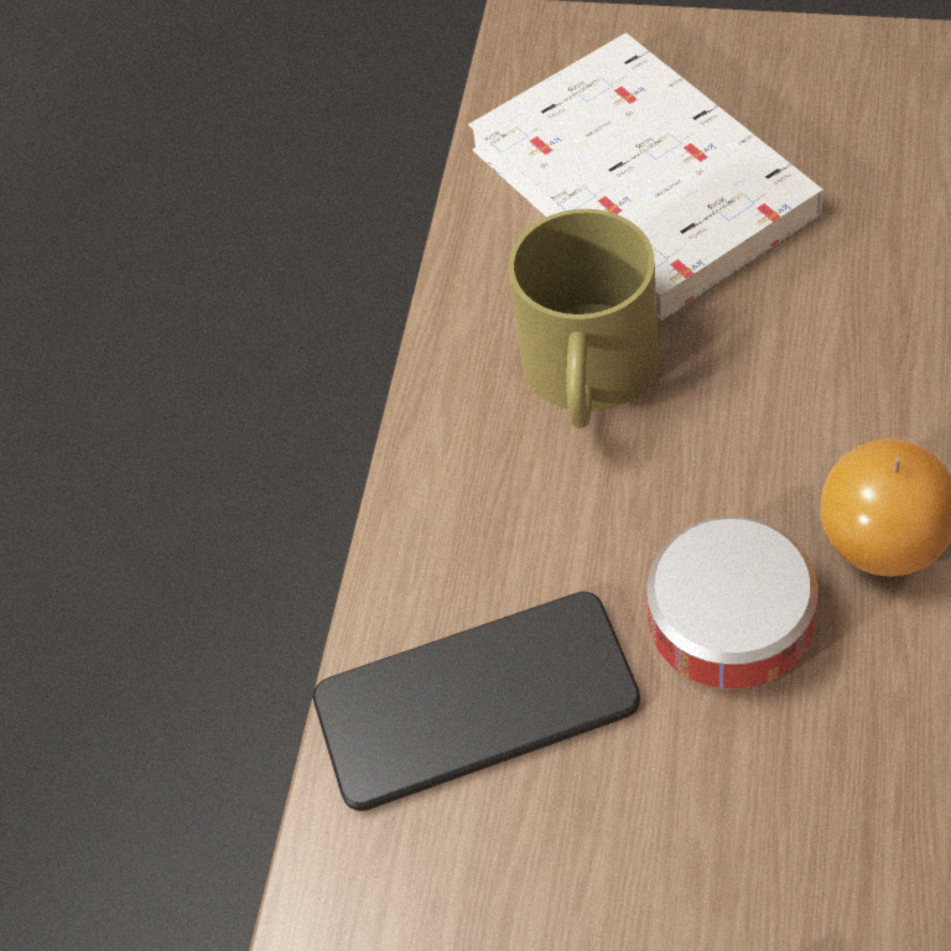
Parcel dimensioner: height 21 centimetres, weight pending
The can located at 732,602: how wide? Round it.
8 centimetres.
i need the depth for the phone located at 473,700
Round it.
83 centimetres.
